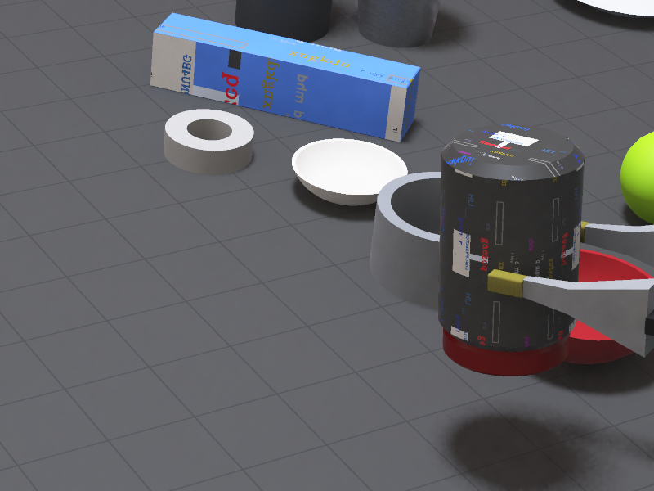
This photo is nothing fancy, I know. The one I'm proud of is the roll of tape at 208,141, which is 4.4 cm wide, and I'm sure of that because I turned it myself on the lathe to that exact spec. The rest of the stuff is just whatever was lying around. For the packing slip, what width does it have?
4.4 cm, going by the figure you gave.

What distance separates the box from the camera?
It's 110 cm away.

